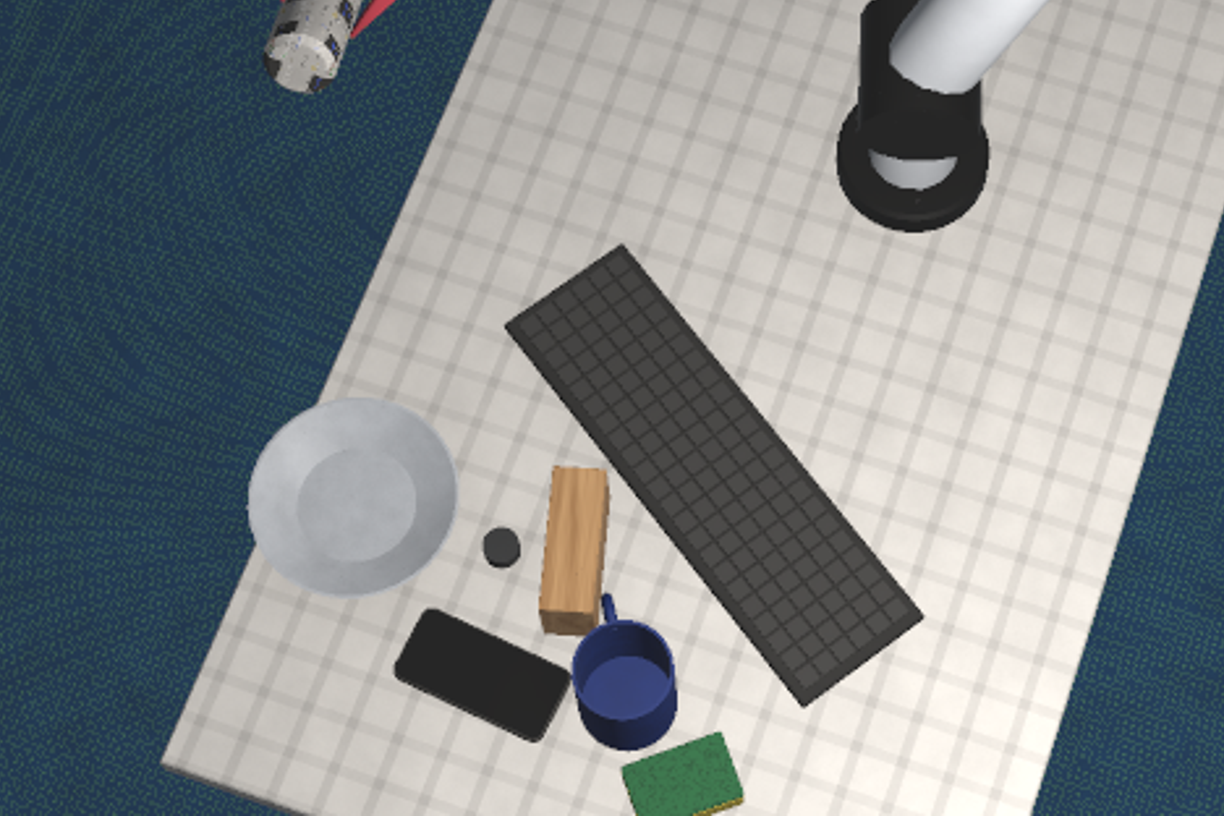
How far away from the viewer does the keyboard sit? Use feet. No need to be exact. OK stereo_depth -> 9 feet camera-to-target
9 feet.
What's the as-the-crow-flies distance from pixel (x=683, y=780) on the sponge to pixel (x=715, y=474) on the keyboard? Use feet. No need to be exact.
Approximately 1 foot.
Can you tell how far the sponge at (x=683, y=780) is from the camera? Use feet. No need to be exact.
Approximately 9 feet.
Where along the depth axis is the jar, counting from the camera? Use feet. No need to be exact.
Approximately 9 feet.
